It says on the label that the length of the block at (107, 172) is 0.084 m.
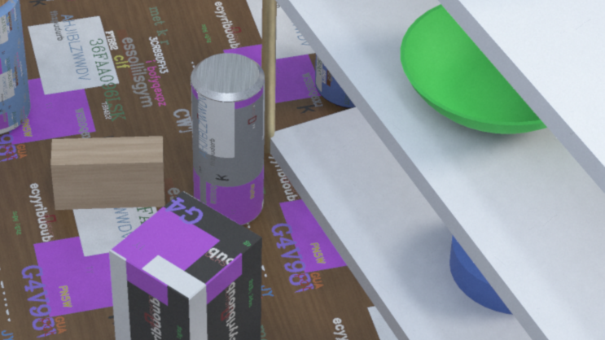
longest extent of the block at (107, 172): 0.084 m
